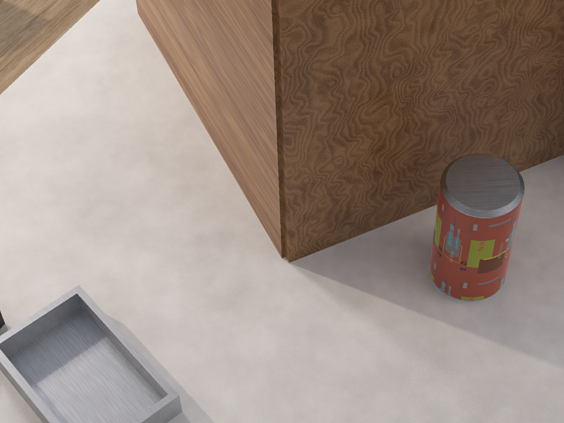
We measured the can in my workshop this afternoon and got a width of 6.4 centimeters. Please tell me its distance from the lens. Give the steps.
Physical size ~ 6.4 cm (given)
Opposite edges: (434, 222), (515, 232)
Size in the image = sqrt((515 - 434)**2 + (232 - 222)**2) = 82 px
Focal length ~ 1150 px
Distance = focal length * physical size / size in the image = 1150 * 6.4 / 82 = 89.8 cm
